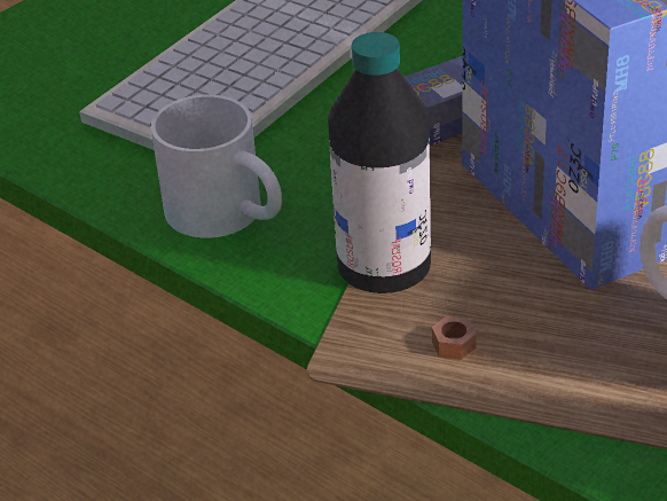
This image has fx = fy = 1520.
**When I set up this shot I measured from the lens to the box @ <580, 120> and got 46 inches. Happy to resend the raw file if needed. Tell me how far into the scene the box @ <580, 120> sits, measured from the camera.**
The camera is 46 inches from the box @ <580, 120>.

